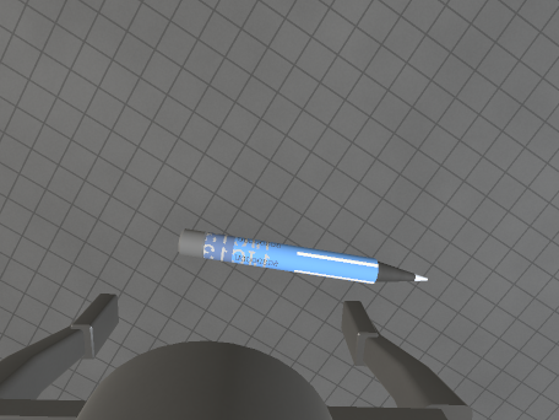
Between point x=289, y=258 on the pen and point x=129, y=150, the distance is 7.6 centimeters.
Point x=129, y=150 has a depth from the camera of 13.8 centimeters.
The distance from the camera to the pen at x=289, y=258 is 14.1 centimeters.
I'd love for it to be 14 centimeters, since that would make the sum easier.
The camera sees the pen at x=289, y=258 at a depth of 14.1 centimeters.
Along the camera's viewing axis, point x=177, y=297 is 15.4 centimeters out.
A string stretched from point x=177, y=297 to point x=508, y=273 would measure 14.1 centimeters.
